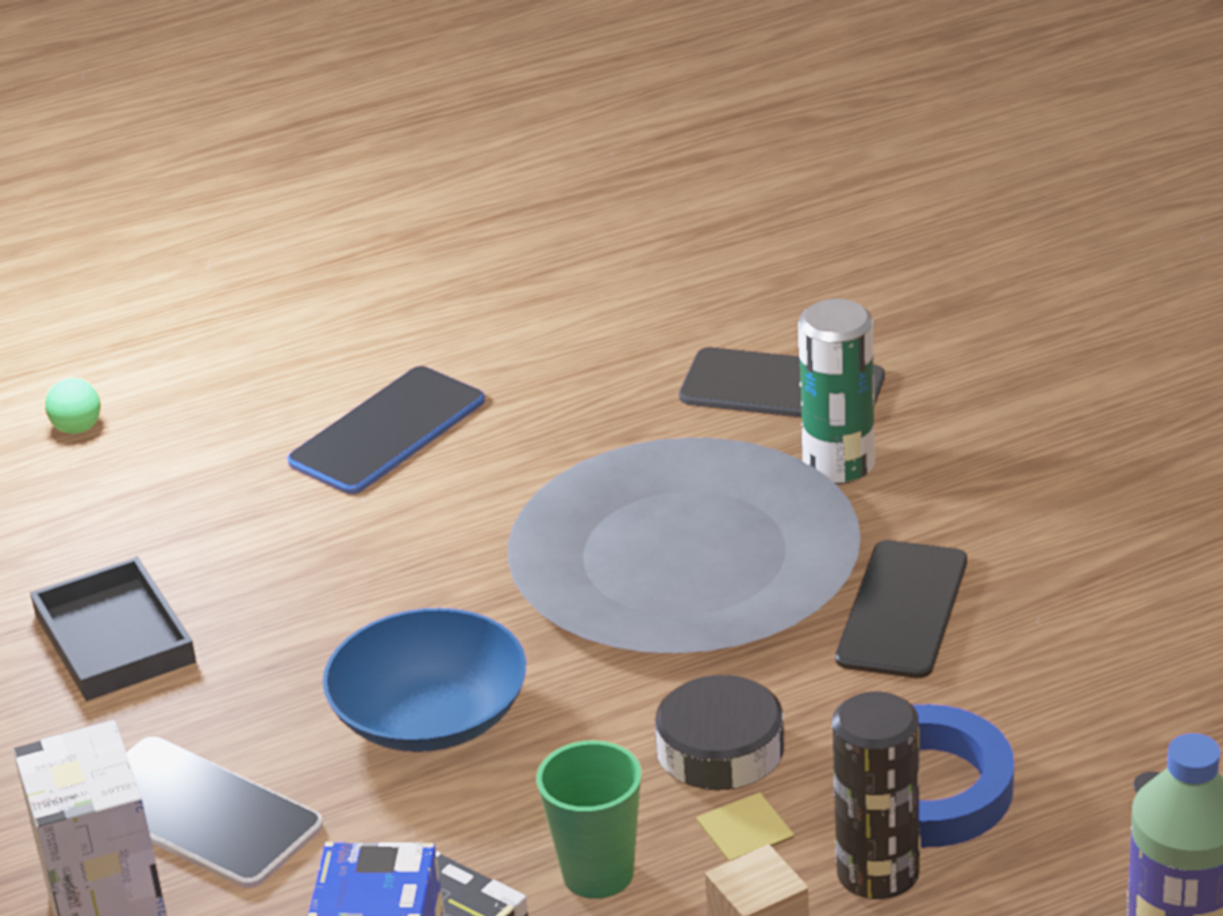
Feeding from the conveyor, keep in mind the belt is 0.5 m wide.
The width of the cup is 0.06 m.
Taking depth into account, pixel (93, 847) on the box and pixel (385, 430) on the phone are 0.57 m apart.
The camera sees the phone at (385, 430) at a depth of 2.38 m.
